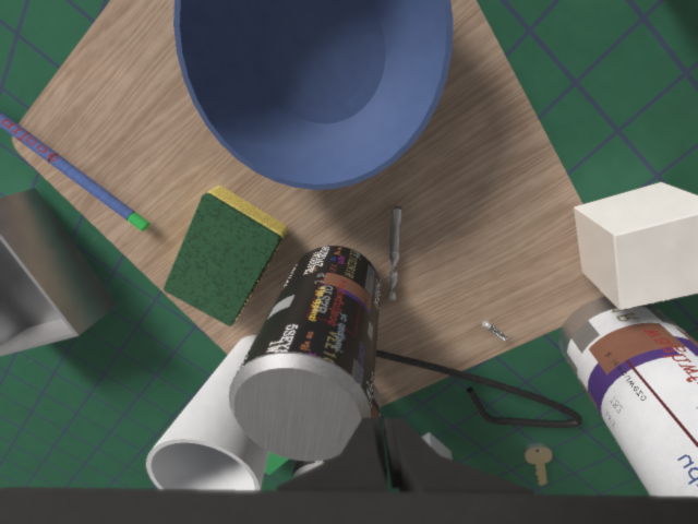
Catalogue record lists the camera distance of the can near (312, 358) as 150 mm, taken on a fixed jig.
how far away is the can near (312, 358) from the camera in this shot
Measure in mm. 150
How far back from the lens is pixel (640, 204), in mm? 200
